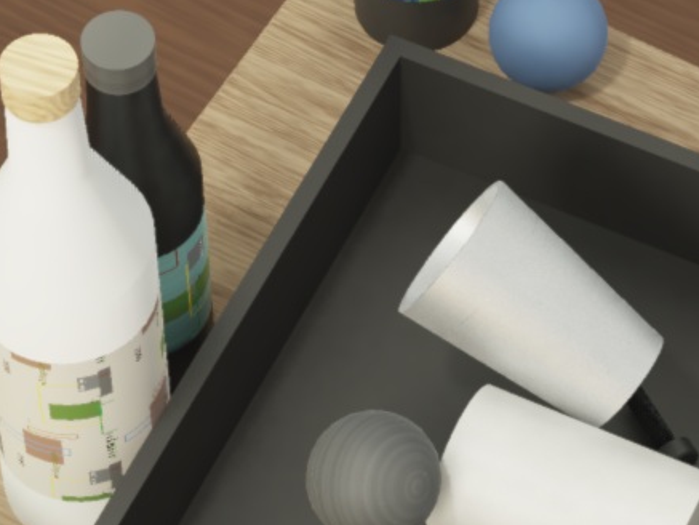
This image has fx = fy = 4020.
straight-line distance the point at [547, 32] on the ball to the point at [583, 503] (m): 0.3
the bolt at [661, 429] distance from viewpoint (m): 1.8
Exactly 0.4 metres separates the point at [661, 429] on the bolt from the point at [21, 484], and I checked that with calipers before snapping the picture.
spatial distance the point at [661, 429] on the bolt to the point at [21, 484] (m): 0.4
